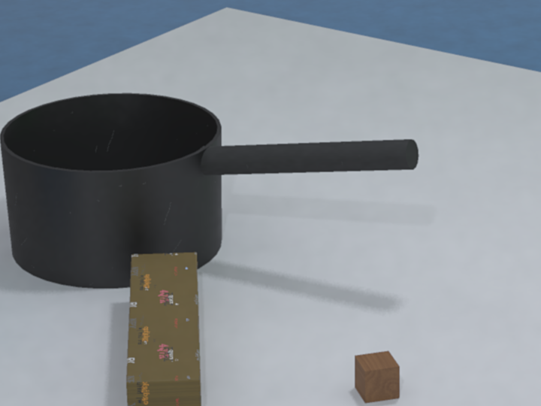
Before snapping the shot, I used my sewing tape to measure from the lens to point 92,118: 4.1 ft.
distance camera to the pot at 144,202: 3.7 ft
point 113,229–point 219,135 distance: 0.3 ft
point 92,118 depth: 4.1 ft
